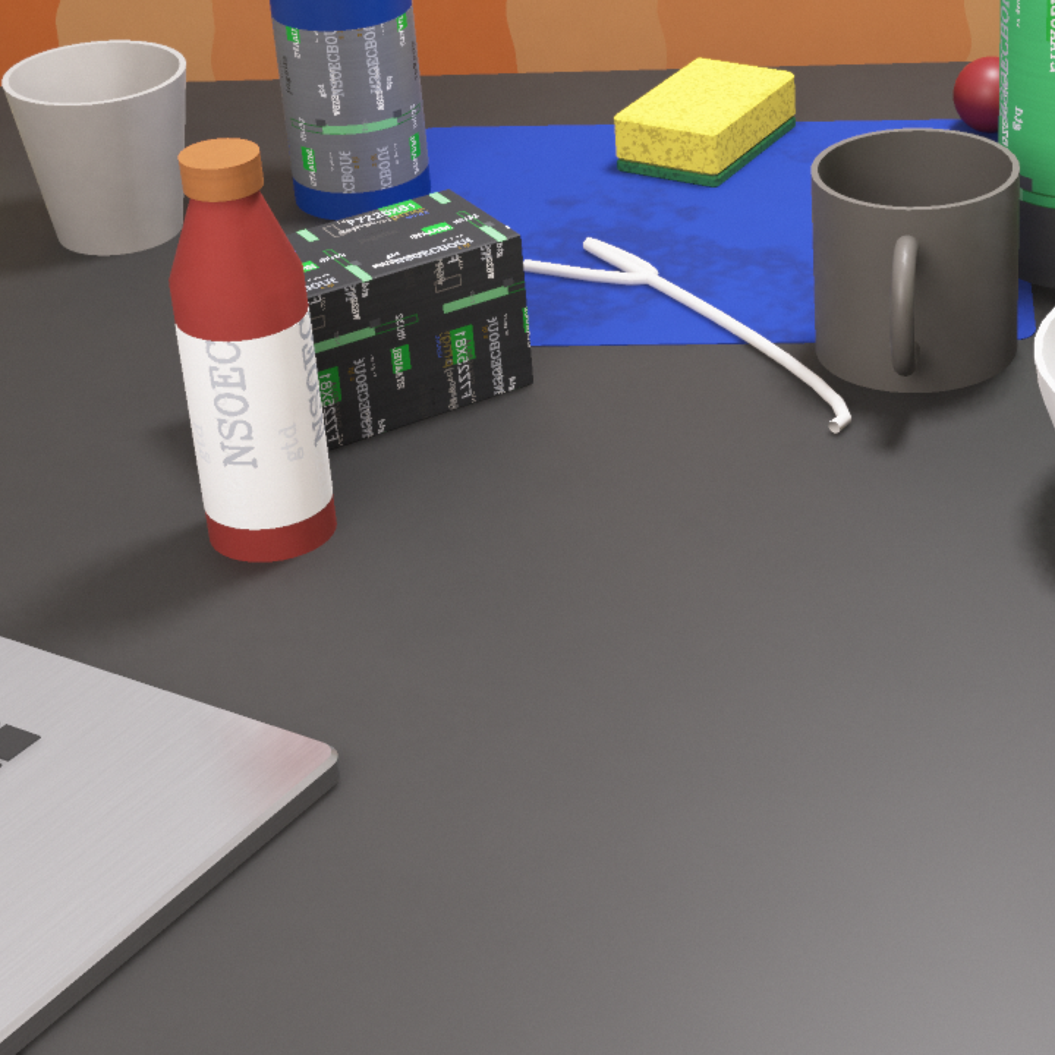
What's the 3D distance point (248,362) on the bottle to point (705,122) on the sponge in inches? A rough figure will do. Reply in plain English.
About 16 inches apart.

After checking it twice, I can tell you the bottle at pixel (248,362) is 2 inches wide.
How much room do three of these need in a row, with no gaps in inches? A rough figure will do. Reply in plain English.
Going by the figure you gave, it's 6 inches.

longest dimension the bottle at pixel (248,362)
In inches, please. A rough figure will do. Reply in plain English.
7 inches end to end.

